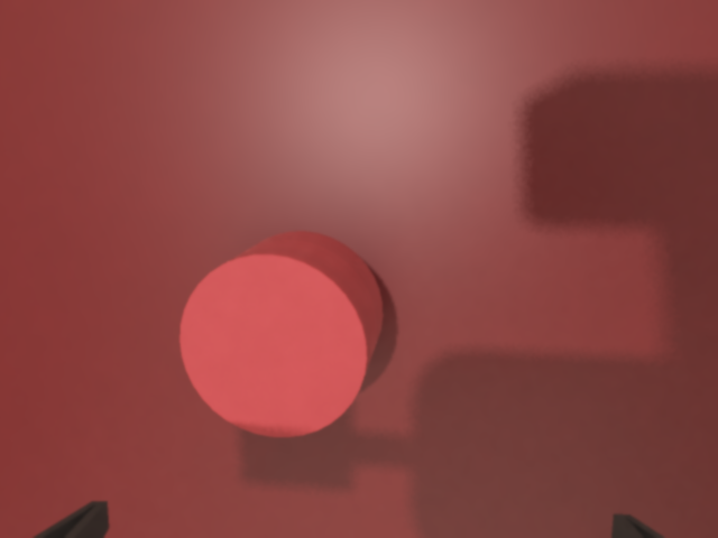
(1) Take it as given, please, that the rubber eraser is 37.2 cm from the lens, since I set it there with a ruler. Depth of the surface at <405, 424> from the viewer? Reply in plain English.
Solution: 19.9 cm from the camera.
